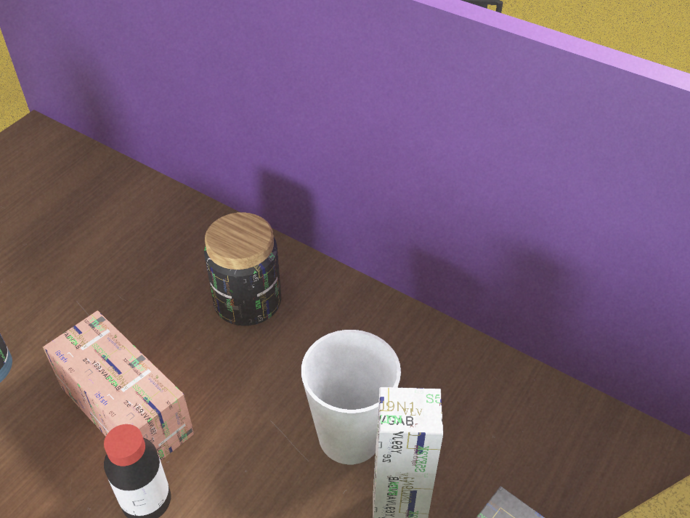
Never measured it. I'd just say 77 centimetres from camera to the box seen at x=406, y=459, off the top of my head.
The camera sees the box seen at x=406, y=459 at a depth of 59 centimetres.
